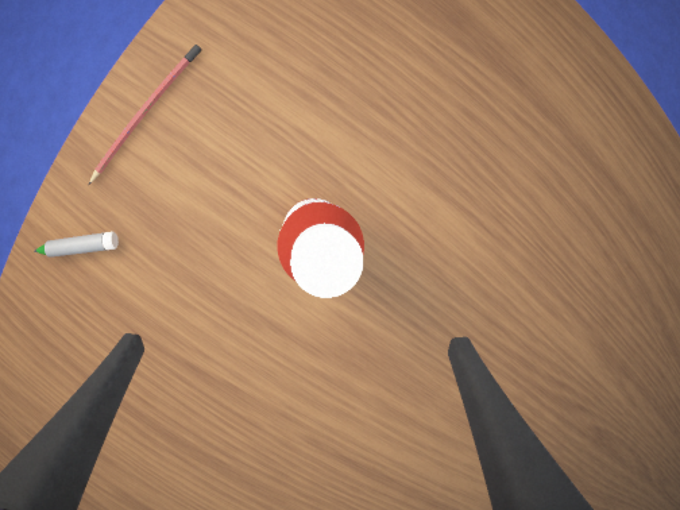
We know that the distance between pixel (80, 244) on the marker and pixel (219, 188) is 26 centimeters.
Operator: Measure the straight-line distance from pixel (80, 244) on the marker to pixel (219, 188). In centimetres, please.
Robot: 26 centimeters
